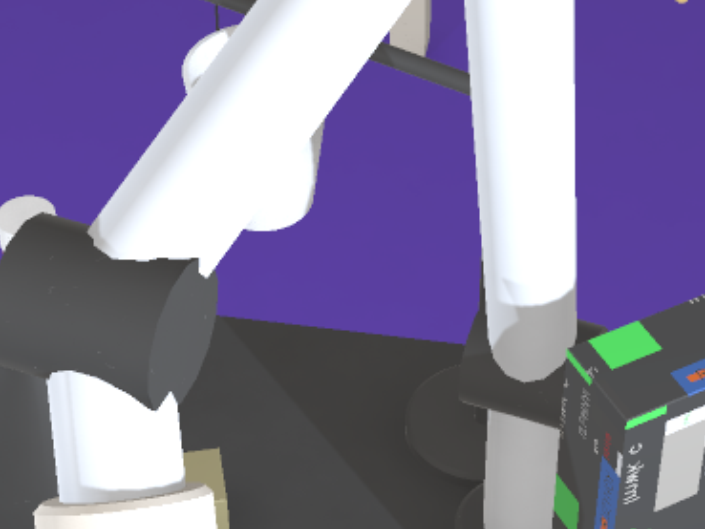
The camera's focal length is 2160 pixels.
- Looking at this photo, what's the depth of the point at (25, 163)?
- 2967 mm.
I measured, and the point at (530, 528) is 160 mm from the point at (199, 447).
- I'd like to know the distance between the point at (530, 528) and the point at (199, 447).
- 160 mm.
